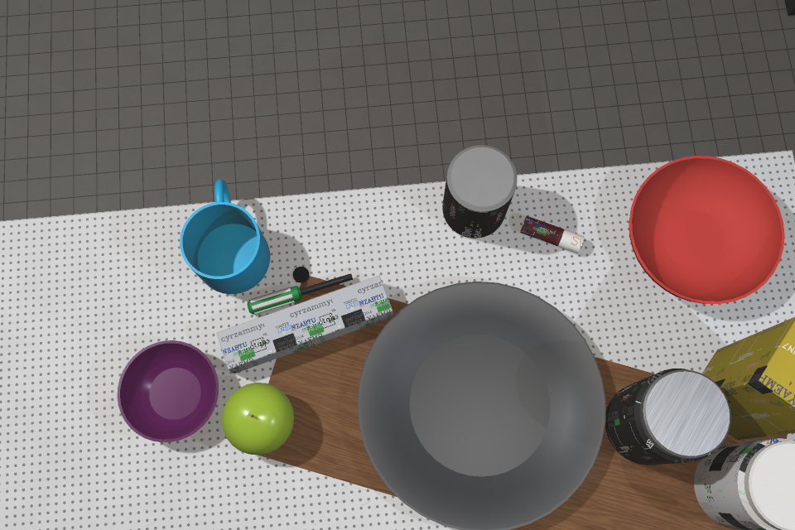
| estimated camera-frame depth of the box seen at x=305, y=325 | 94.3 cm |
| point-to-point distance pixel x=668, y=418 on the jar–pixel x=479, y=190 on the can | 29.3 cm |
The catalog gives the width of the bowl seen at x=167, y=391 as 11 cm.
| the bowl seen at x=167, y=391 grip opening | 11 cm |
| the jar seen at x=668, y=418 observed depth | 83.2 cm |
